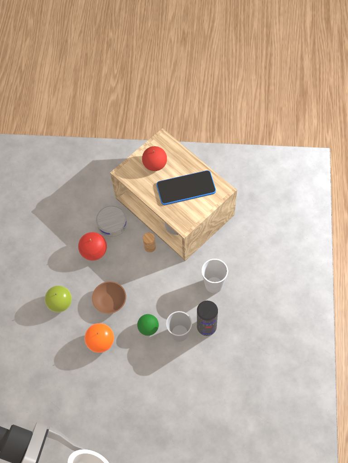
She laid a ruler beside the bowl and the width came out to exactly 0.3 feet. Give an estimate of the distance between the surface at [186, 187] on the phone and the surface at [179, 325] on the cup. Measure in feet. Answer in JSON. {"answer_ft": 1.2}
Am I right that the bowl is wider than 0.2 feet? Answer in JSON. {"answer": true}
